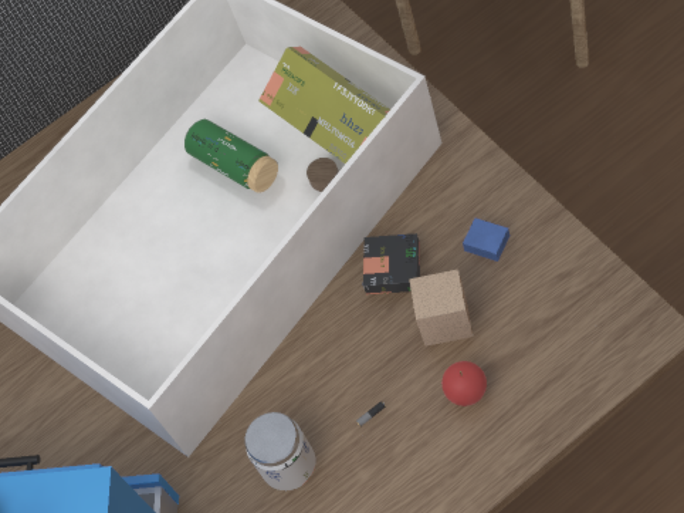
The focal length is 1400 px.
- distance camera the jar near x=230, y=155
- roughly 209 centimeters
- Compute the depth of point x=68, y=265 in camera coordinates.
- roughly 213 centimeters
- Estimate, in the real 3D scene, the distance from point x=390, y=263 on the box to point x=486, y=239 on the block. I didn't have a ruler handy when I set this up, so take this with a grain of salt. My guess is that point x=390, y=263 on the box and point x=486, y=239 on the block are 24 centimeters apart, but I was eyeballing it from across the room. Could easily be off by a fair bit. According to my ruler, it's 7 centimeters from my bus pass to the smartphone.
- roughly 14 centimeters
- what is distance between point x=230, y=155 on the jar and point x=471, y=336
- roughly 46 centimeters
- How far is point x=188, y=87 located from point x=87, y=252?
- roughly 31 centimeters
